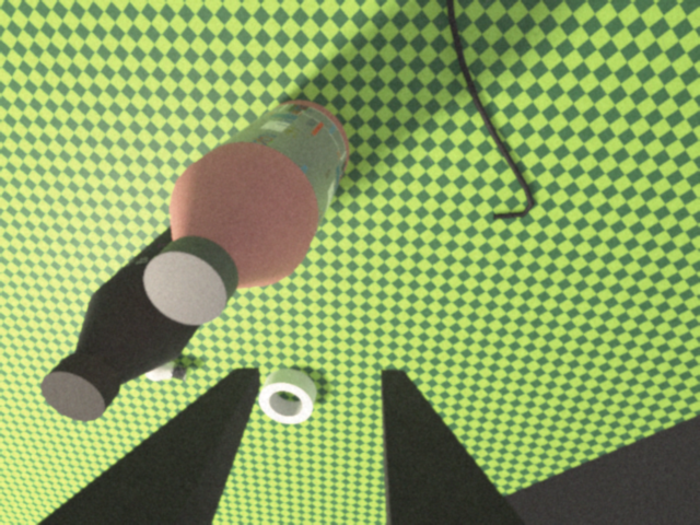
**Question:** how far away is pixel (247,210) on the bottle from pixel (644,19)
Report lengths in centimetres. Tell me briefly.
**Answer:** 25.1 centimeters

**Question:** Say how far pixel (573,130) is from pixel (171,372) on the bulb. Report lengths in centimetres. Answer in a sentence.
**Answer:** I'd say 37.6 centimeters.

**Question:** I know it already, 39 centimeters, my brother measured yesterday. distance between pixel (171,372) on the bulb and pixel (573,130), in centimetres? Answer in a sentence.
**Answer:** It comes to 39 centimeters.

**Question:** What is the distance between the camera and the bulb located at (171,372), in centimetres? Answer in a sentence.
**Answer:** The depth is 44 centimeters.

